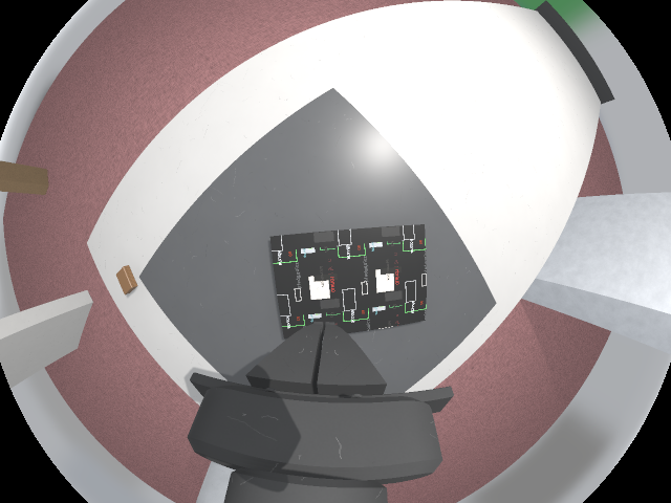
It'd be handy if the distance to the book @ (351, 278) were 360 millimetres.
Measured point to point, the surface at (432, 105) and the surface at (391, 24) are 198 millimetres apart.
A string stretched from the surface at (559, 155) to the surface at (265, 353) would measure 720 millimetres.
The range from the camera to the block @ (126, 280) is 224 millimetres.
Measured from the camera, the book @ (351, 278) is 256 millimetres away.
